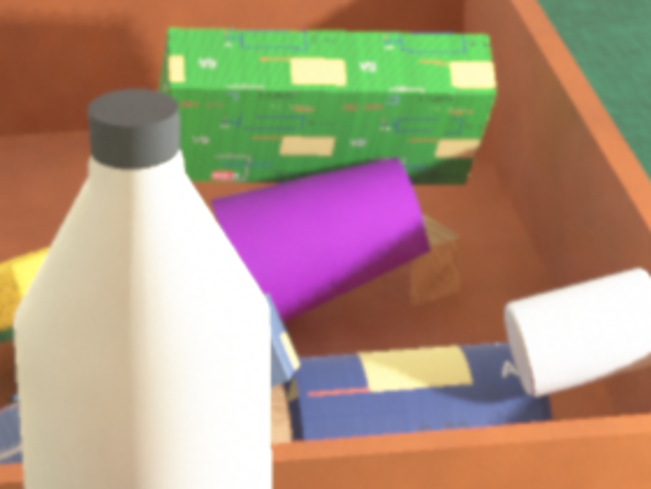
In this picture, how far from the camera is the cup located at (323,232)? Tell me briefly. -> Close to 128.8 cm.
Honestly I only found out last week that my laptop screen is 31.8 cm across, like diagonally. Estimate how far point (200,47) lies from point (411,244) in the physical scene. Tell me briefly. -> Around 14.8 cm, point to point.
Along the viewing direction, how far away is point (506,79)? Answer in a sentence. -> I'd estimate 146.2 cm.
